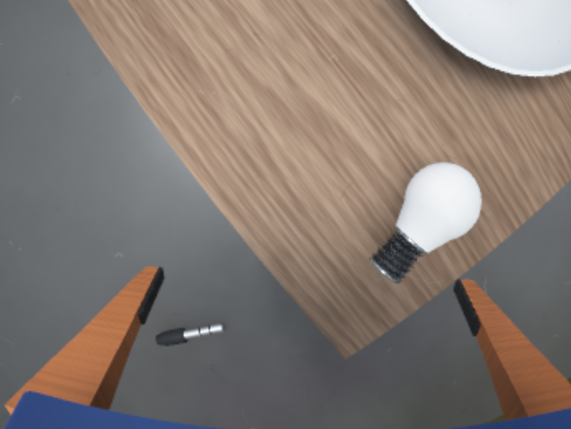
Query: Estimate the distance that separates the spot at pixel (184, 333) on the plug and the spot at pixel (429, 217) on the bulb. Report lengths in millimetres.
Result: Approx. 180 mm
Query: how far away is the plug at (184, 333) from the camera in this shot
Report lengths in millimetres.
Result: Approx. 278 mm
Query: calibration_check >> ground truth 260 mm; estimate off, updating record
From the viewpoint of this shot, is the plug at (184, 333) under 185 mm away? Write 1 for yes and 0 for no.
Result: 0
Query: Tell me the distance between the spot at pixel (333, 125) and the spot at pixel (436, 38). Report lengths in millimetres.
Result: Approx. 84 mm
